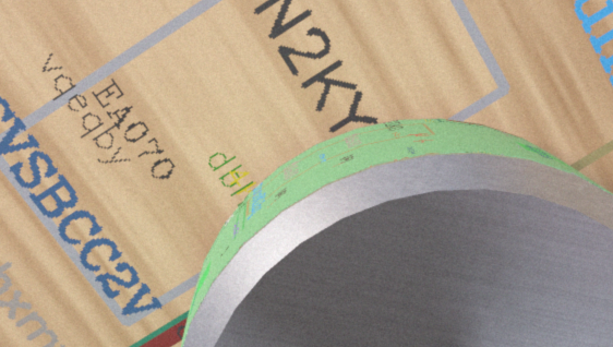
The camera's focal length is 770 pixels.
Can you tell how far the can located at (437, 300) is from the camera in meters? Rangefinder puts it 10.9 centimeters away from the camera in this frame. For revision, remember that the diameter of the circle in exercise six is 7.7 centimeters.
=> 0.109
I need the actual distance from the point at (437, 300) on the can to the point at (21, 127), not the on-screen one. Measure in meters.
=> 0.078
